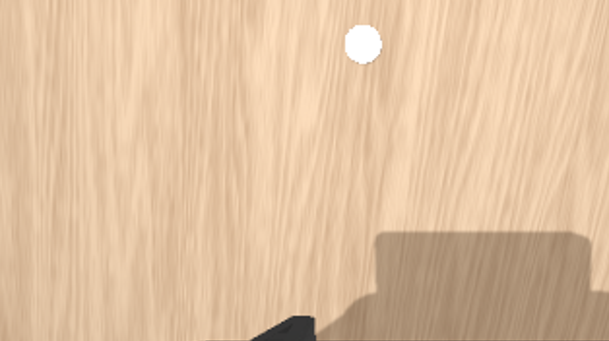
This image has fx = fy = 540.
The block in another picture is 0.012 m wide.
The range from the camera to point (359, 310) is 0.31 m.
